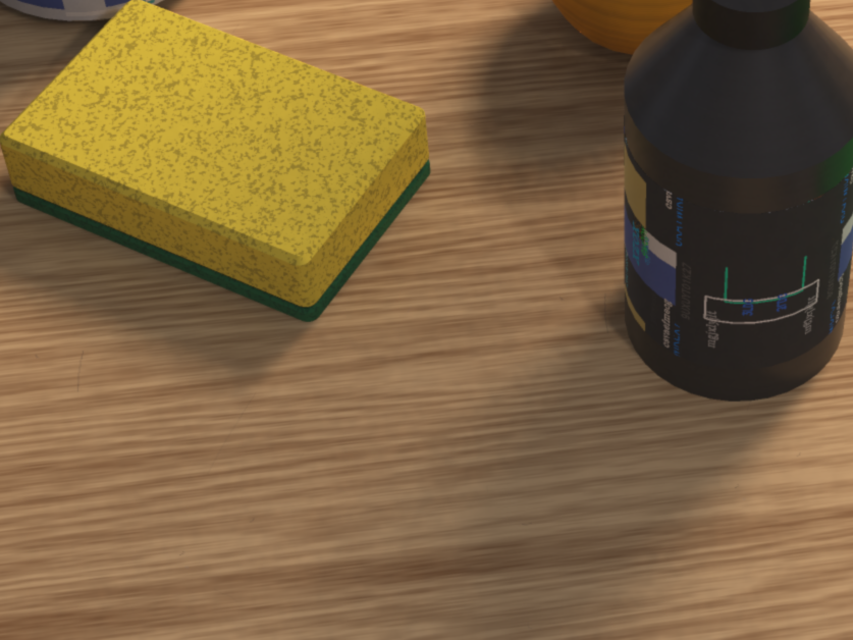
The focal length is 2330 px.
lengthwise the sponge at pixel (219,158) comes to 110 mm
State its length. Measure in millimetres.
110 mm
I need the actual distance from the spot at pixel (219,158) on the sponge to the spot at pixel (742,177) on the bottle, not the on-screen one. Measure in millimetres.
175 mm
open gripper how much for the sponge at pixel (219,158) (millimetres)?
74 mm
